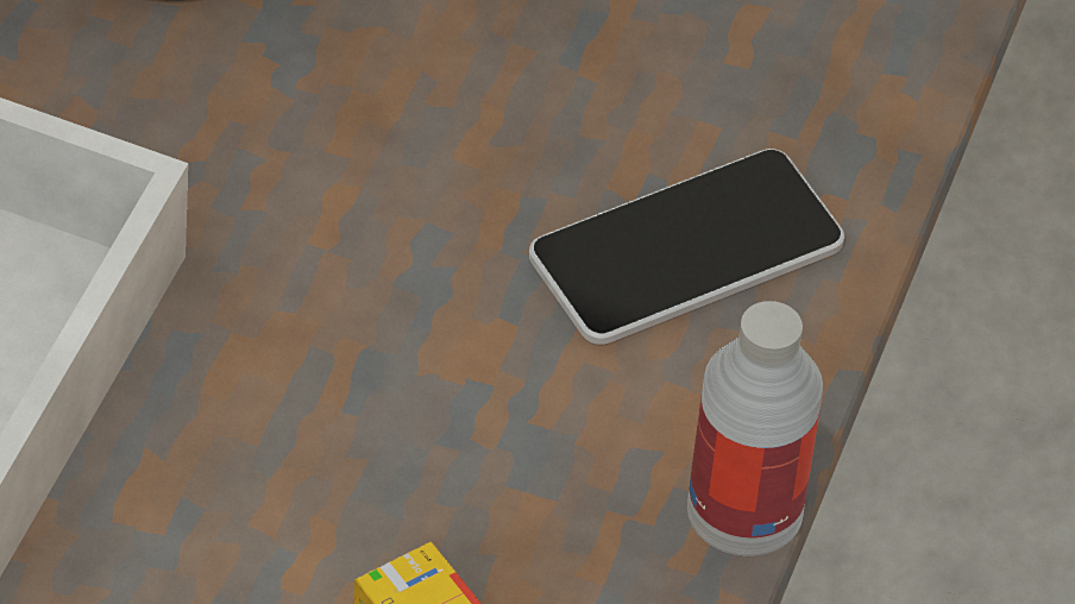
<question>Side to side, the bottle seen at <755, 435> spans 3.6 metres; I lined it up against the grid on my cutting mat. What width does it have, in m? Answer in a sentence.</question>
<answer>That 3.6 metres doesn't fit this picture. I'd estimate 0.06 metres.</answer>
